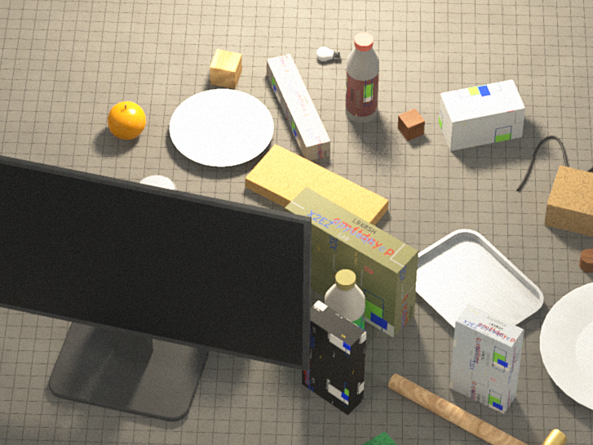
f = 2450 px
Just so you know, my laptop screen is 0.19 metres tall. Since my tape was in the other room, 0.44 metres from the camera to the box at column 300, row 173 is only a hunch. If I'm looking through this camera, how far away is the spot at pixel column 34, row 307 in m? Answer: 3.68 metres
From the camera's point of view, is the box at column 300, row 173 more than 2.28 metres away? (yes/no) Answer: yes
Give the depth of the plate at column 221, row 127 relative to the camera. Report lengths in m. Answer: 4.05 metres
